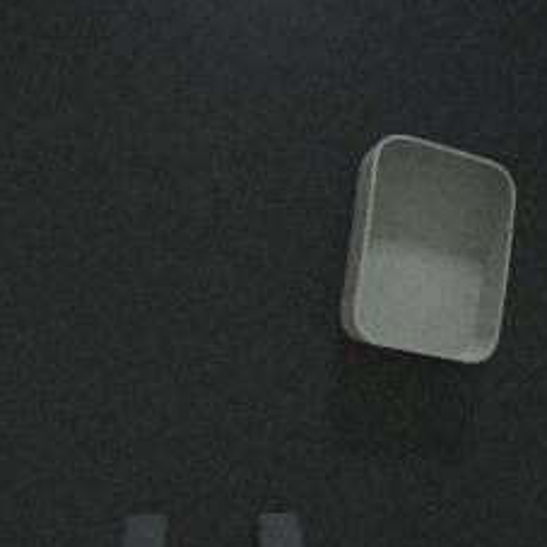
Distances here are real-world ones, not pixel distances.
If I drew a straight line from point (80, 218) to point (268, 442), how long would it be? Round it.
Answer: 0.23 m
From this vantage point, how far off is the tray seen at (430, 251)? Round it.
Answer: 0.46 m
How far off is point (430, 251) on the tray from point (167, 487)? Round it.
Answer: 0.29 m
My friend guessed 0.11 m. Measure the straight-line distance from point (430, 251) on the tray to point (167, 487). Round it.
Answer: 0.29 m
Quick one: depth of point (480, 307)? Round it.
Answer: 0.46 m
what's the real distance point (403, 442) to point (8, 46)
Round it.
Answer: 0.48 m
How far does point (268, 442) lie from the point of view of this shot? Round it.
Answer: 0.43 m
